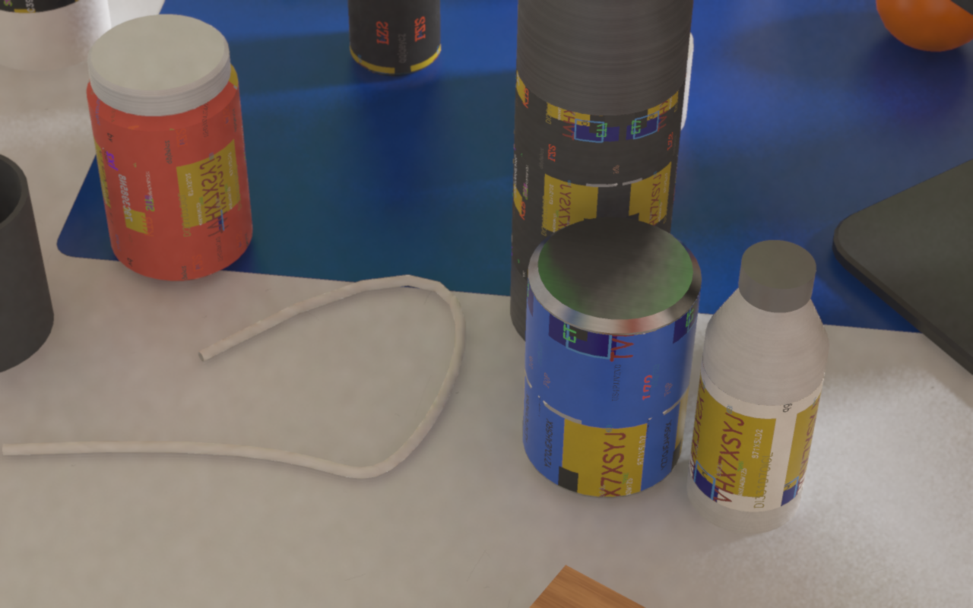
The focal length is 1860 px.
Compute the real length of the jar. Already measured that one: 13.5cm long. 13.5cm.
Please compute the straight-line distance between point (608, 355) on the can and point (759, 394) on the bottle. Approximately 6.5cm.
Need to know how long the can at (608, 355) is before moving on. Approximately 12.8cm.
